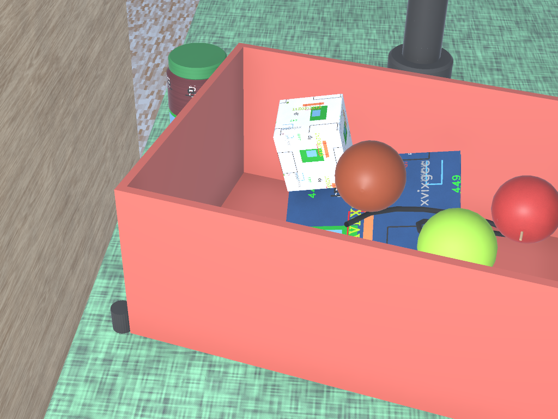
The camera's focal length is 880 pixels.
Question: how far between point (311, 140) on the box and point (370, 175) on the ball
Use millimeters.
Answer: 110

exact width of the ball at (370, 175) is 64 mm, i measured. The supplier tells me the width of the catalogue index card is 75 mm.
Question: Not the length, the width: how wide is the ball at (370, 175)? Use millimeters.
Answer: 64

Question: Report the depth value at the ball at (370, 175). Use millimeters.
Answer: 782

